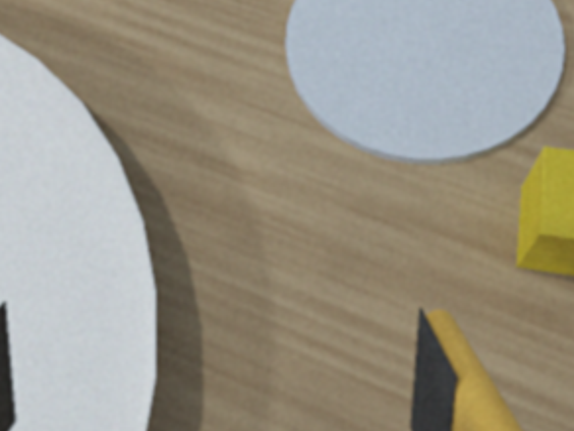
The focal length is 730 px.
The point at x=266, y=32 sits 0.27 m from the camera.
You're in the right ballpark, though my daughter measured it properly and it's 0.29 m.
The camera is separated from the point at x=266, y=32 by 0.29 m.
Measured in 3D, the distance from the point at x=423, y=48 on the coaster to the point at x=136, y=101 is 0.11 m.
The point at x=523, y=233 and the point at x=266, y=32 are 0.126 m apart.
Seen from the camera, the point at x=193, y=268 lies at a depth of 0.251 m.
